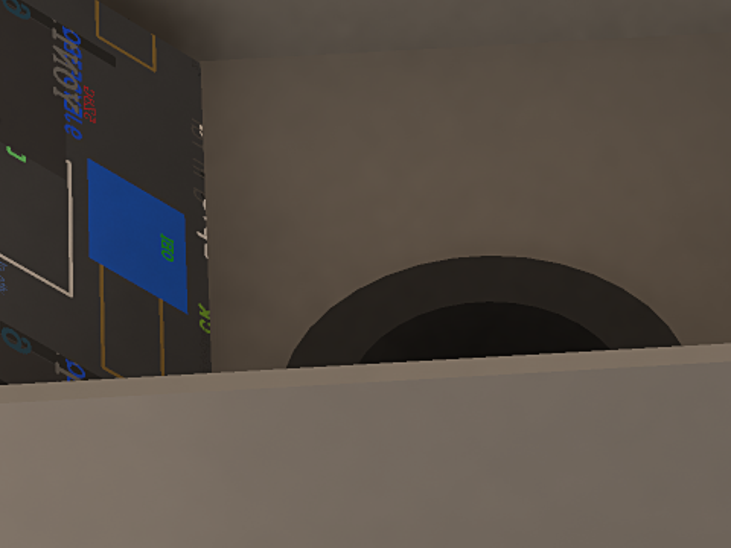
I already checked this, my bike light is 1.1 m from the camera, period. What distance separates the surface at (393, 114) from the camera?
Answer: around 1.66 m
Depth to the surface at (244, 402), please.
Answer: around 1.42 m
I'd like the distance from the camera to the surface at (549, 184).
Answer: around 1.64 m
